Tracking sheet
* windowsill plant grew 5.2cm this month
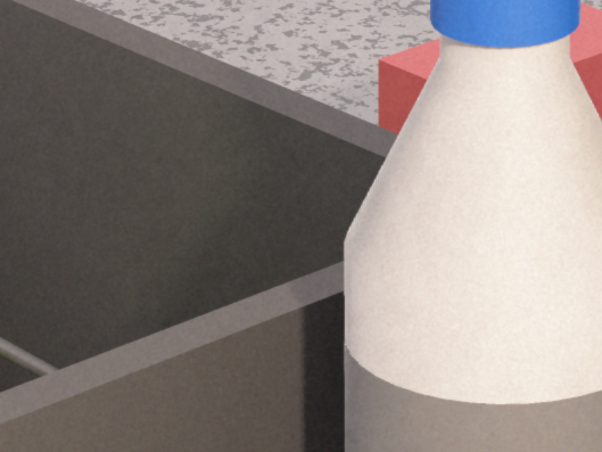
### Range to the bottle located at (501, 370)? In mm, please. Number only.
992

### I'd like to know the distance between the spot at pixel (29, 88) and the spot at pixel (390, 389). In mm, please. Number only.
233

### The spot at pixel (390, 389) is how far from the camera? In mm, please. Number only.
1005

